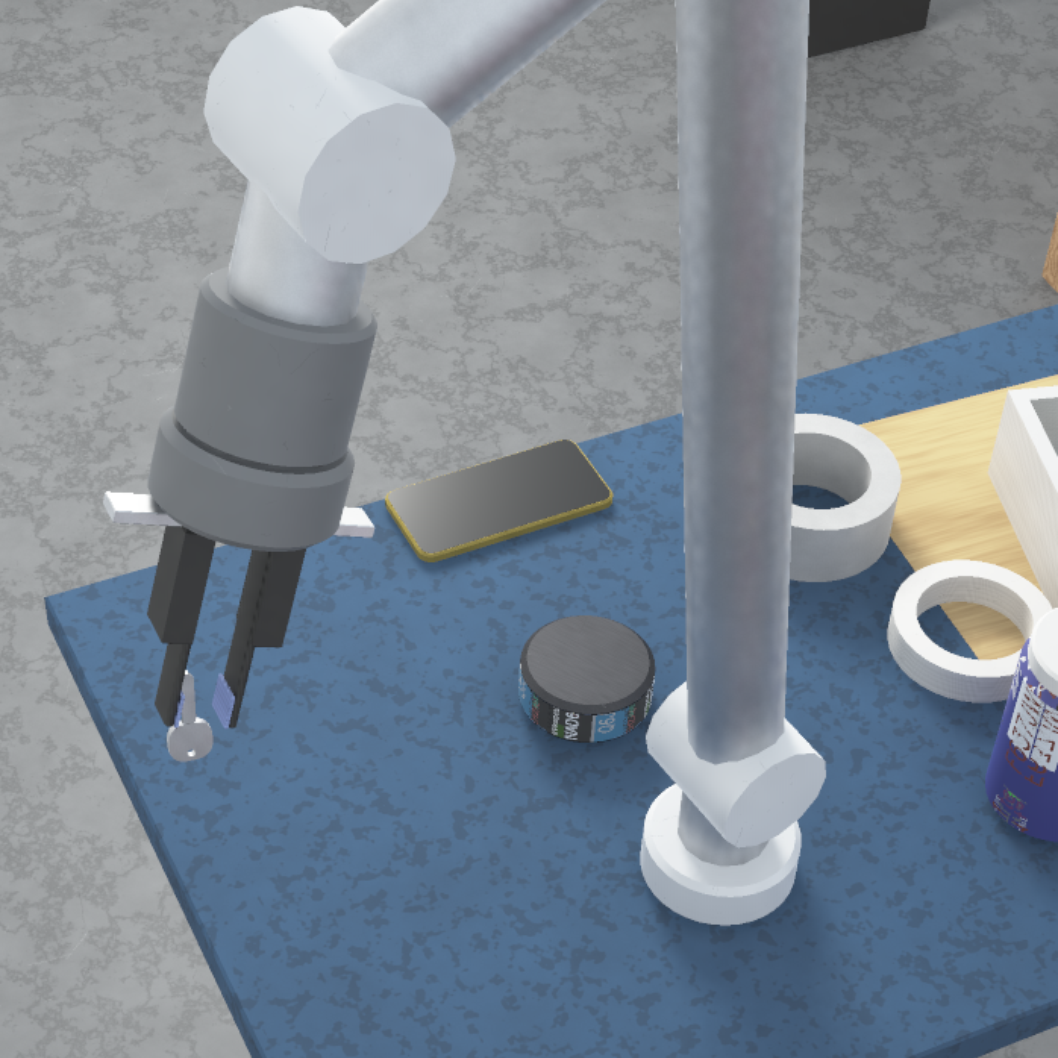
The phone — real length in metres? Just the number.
0.147
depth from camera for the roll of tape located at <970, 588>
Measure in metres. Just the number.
1.605
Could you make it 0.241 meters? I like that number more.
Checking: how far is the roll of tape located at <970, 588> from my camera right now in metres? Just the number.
1.605
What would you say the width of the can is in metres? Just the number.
0.084
